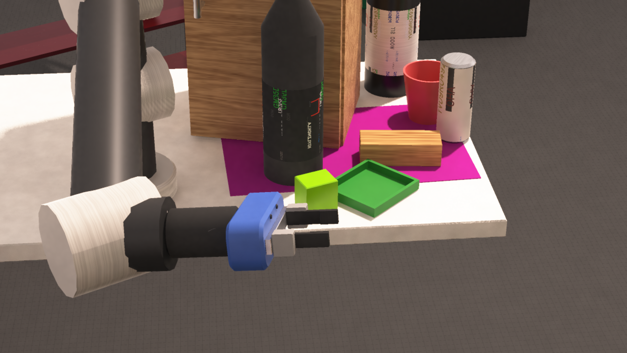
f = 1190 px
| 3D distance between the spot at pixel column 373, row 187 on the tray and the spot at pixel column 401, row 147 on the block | 8 cm |
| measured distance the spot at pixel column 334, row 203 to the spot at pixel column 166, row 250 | 47 cm |
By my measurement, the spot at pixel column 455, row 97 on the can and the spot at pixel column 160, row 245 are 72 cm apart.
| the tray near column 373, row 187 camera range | 172 cm |
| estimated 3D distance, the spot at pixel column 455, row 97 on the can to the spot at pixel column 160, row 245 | 72 cm |
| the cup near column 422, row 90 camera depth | 185 cm |
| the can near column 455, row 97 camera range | 180 cm |
